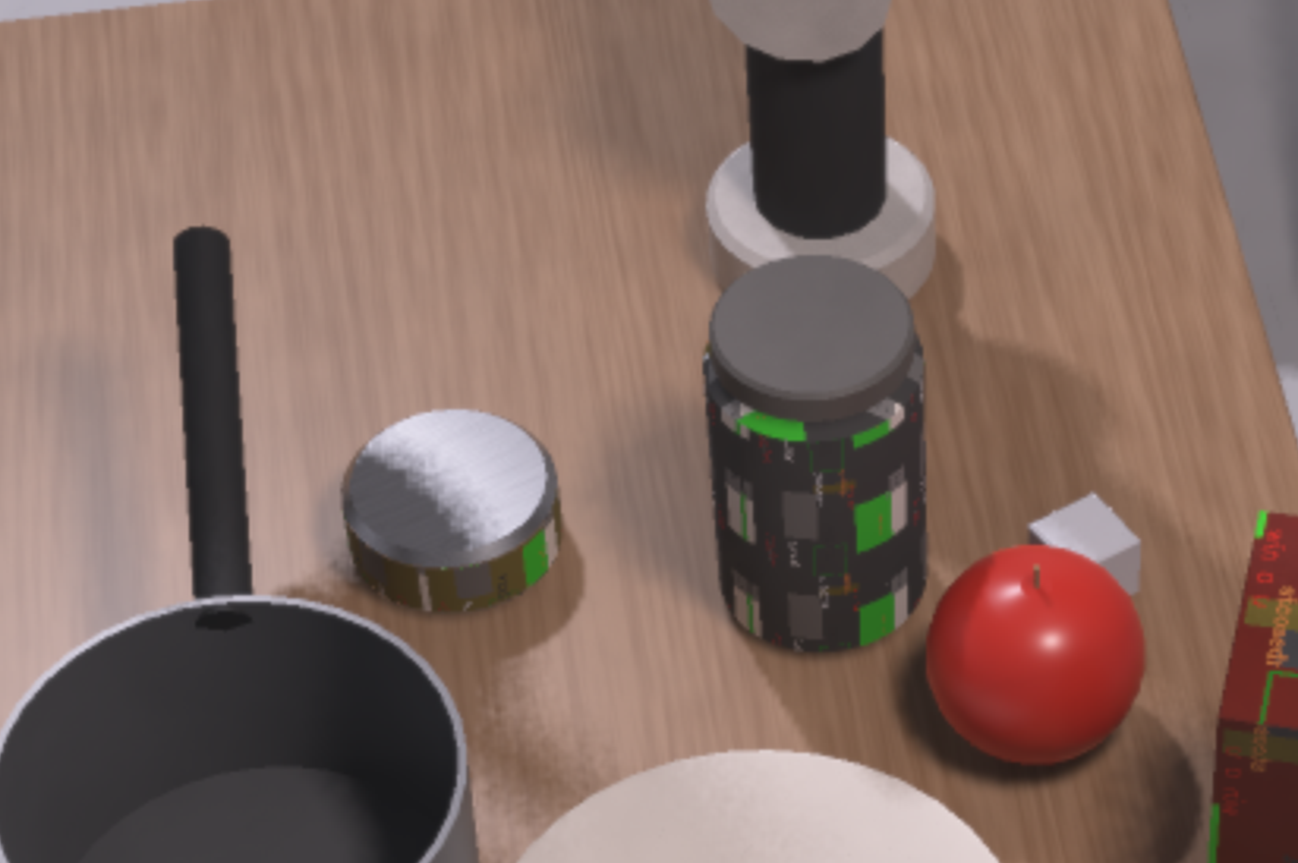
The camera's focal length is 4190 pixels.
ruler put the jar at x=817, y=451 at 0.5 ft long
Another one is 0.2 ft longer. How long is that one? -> 0.7 ft
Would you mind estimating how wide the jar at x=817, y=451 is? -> about 0.3 ft
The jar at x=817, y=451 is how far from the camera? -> about 5 ft
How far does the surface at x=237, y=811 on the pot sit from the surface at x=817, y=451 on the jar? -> about 0.8 ft
